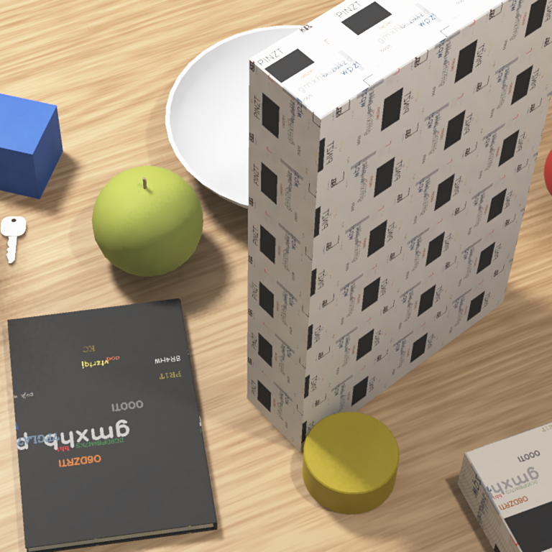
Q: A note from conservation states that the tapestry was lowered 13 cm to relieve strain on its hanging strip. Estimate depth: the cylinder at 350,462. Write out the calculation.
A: Real size ≈ 6.1 cm
Edge pixels: (302, 462), (397, 462)
Size in the image = 397 − 302 = 95 px
Focal length ≈ 1530 px
Distance from the camera = focal length × real size / size in the image = 1530 × 6.1 / 95 = 98.2 cm
